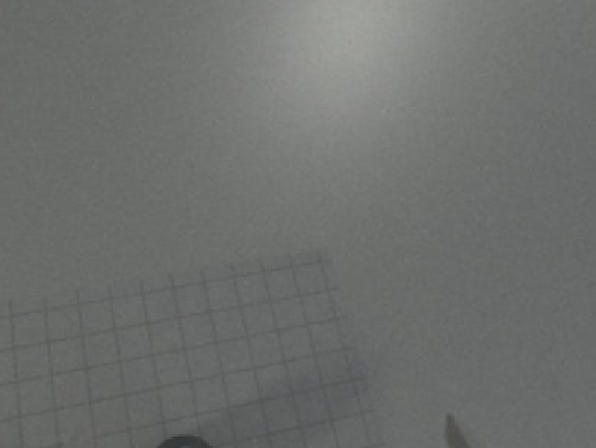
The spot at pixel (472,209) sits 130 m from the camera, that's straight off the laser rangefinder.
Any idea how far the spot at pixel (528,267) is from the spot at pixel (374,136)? Approx. 0.189 m
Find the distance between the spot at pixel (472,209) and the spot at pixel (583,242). Approx. 0.111 m
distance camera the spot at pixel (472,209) Roughly 0.578 m. The 130 m figure must have the wrong number or unit.
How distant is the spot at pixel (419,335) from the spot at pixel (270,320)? Approx. 0.132 m
